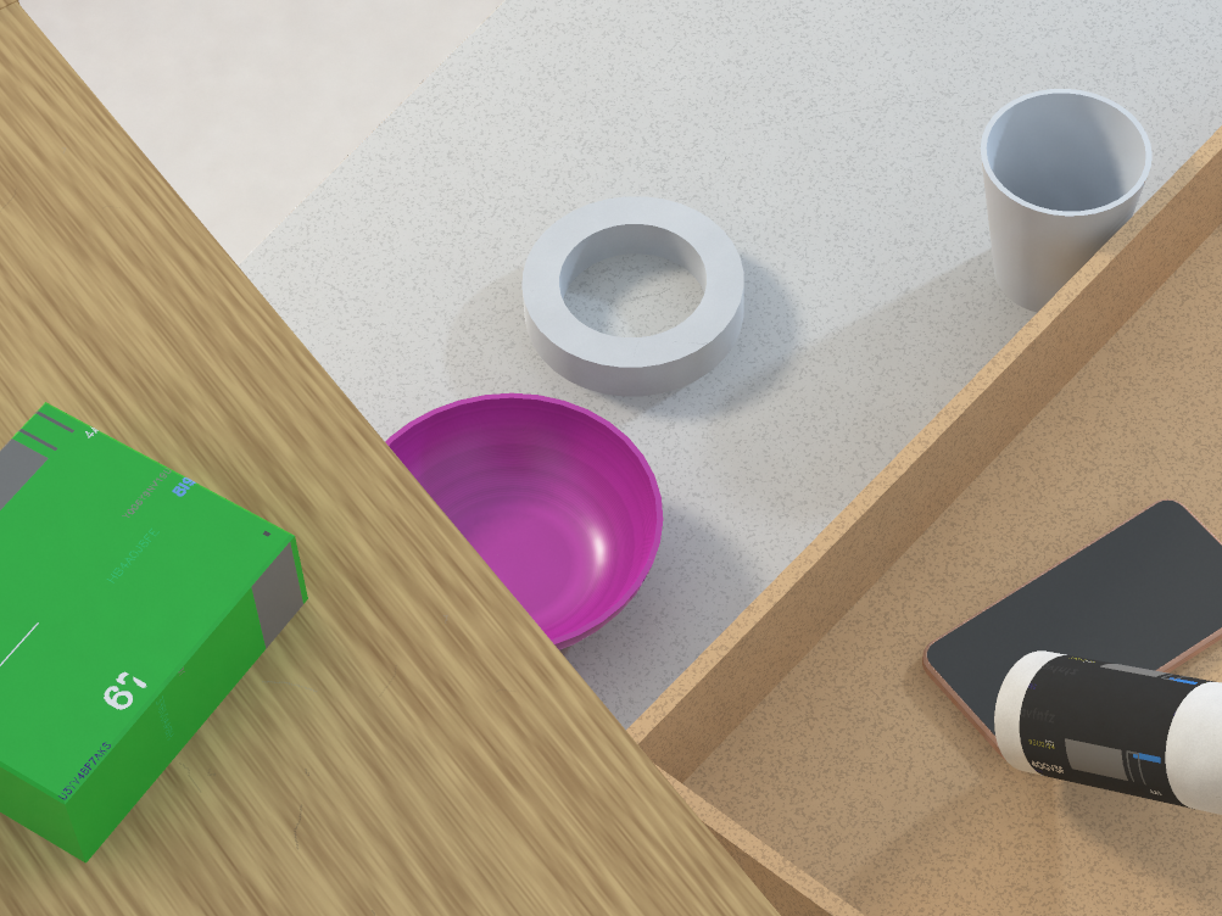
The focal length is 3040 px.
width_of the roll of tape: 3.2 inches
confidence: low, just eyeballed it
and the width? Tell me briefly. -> 4.4 inches wide.
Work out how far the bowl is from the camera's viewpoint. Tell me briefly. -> Roughly 59.3 inches from the viewpoint.
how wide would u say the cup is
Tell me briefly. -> Approximately 3.7 inches.
